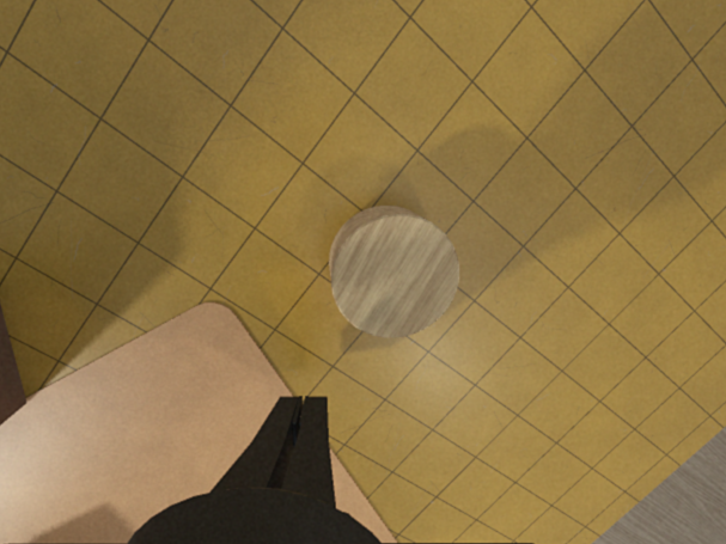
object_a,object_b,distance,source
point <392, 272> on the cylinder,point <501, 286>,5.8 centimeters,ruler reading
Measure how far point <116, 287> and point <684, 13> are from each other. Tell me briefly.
The Euclidean distance from point <116, 287> to point <684, 13> measures 22.5 centimeters.
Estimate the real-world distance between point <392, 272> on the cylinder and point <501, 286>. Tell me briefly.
A straight line from point <392, 272> on the cylinder to point <501, 286> would be 5.8 centimeters long.
